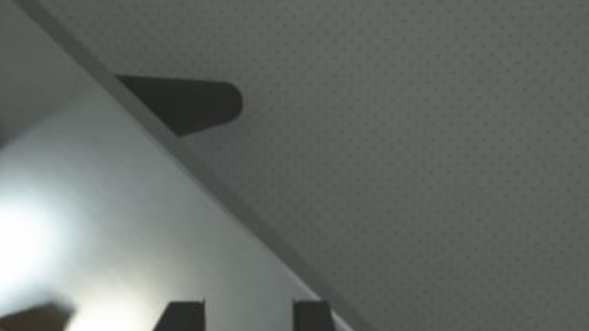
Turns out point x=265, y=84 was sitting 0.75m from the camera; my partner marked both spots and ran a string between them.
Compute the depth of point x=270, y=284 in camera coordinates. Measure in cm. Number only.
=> 19.2
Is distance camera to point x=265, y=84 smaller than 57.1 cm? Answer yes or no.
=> no
